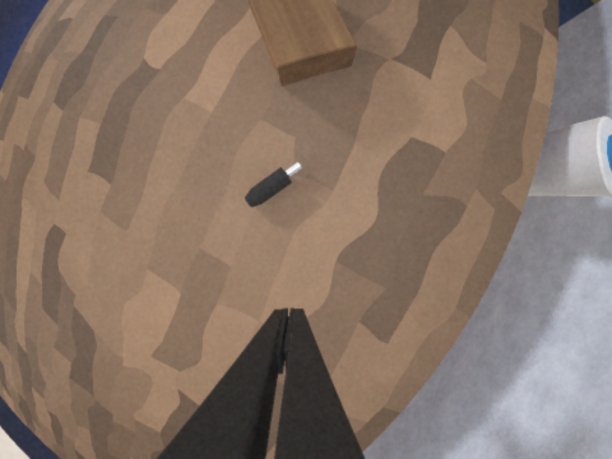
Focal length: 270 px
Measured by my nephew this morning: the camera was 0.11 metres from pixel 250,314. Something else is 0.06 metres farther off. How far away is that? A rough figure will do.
0.17 metres.
